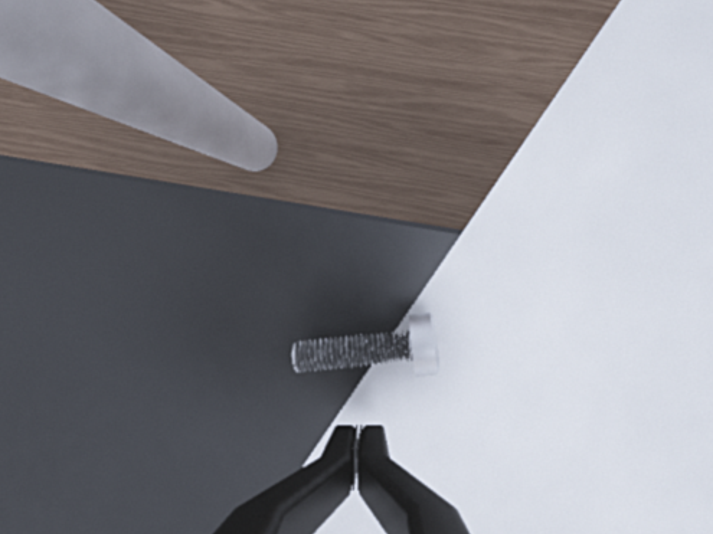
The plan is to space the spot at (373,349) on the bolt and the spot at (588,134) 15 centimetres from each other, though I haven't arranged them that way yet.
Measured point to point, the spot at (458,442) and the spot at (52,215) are 19 centimetres apart.
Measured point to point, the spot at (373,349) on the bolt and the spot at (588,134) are 11 centimetres apart.
